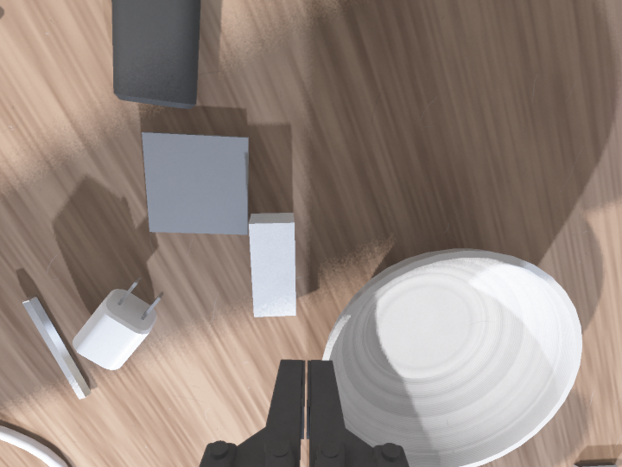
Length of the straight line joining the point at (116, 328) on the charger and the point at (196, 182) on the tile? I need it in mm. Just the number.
76

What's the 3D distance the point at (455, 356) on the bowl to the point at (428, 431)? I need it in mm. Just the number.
42

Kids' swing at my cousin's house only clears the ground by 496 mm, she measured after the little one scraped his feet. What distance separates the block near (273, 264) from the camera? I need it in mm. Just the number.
187

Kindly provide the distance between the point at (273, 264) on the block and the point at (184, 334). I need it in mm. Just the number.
69

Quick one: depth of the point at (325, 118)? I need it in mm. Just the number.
183

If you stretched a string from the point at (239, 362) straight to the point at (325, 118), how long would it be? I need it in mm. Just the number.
138

